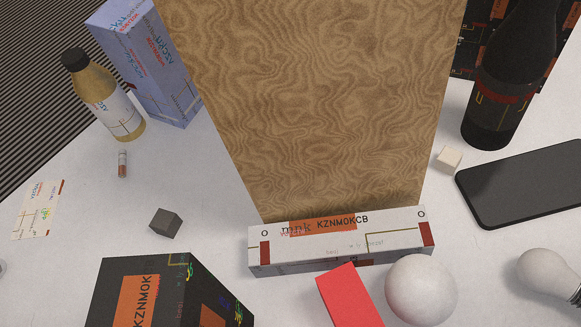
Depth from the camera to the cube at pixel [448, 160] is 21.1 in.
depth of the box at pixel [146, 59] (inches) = 21.7
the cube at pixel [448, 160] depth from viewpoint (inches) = 21.1
